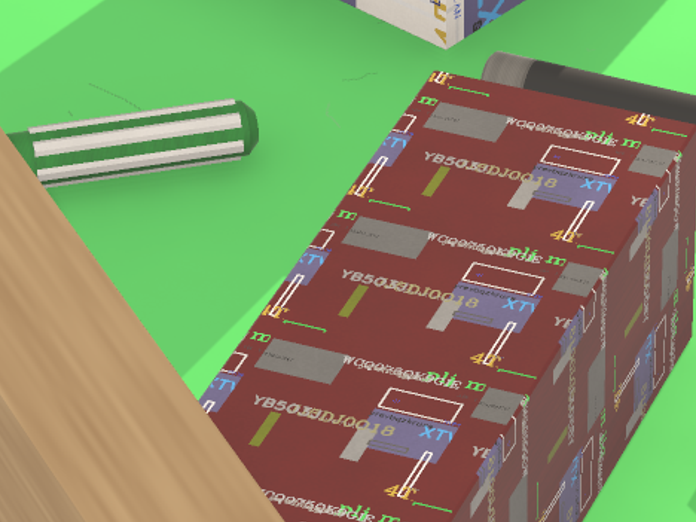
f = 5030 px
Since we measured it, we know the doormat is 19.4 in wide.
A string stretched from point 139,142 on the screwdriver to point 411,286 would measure 6.6 in.
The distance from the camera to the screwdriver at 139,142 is 52.1 in.
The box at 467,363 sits 45.3 in from the camera.
